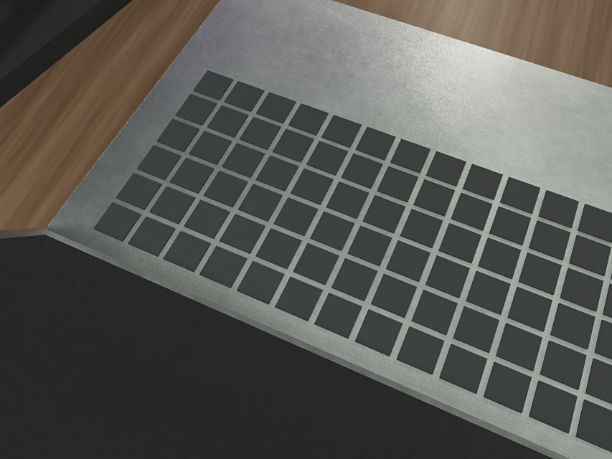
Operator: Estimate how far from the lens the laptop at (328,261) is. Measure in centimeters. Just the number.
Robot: 27.6
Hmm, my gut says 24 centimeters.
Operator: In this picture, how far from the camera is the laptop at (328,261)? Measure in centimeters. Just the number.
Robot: 27.6
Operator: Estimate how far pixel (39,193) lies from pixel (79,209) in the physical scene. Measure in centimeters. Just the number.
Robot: 3.4
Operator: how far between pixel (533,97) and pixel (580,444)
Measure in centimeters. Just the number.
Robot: 18.1
